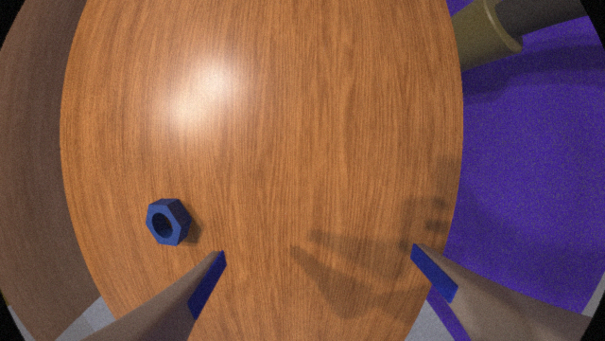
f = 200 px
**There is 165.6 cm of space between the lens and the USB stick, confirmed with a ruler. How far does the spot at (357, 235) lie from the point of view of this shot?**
16.6 cm.

